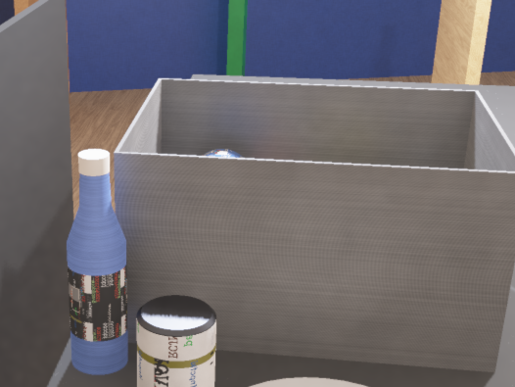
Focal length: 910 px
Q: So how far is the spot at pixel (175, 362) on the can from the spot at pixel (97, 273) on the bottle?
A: 132 mm.
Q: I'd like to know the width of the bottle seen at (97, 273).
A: 57 mm.
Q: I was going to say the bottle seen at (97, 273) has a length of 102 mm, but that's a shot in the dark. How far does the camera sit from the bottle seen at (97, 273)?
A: 895 mm.
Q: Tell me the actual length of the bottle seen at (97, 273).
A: 236 mm.
